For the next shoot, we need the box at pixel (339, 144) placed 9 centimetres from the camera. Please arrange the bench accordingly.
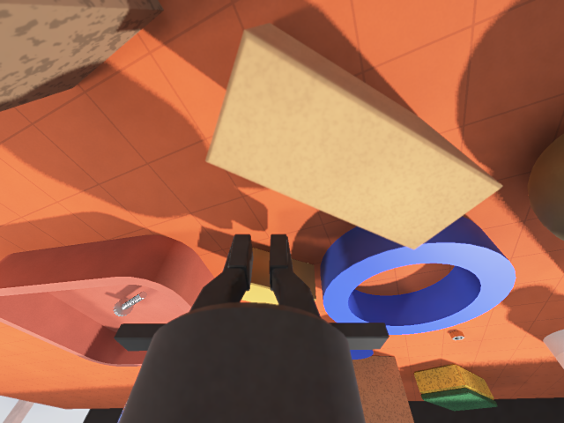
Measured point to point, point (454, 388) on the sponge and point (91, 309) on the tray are 41 centimetres apart.
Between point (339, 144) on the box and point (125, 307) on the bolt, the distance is 22 centimetres.
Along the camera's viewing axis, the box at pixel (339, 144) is 5 centimetres out.
